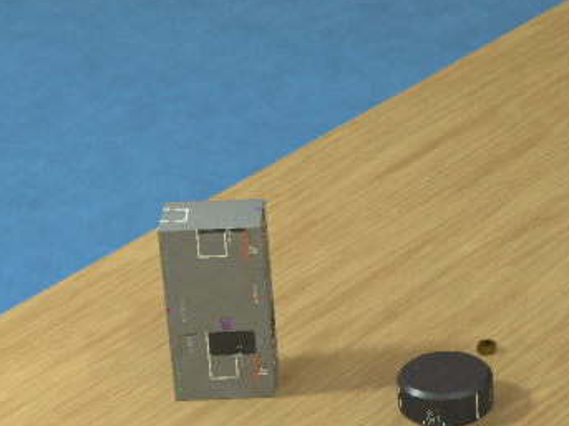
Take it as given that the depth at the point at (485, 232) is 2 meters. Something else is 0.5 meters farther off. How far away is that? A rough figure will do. 2.5 meters
